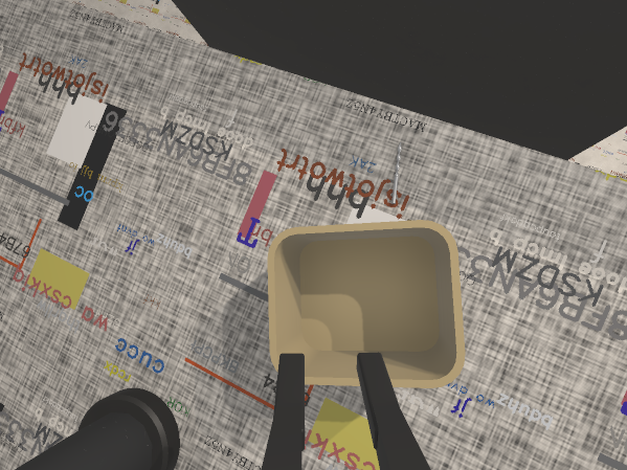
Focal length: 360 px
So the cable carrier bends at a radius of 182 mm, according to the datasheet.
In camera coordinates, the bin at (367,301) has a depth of 283 mm.
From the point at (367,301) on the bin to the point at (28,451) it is 354 mm.
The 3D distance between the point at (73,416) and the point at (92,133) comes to 270 mm.
